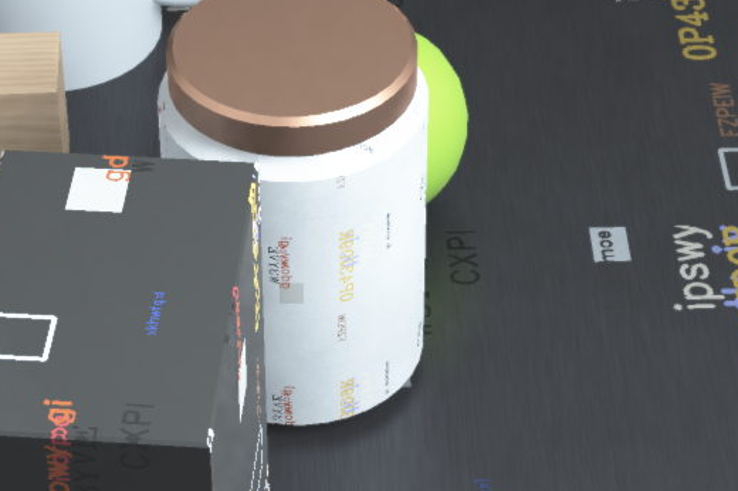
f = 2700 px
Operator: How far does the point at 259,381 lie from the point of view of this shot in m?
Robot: approx. 0.704 metres
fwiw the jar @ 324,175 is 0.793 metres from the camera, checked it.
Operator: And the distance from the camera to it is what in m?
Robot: 0.793 metres
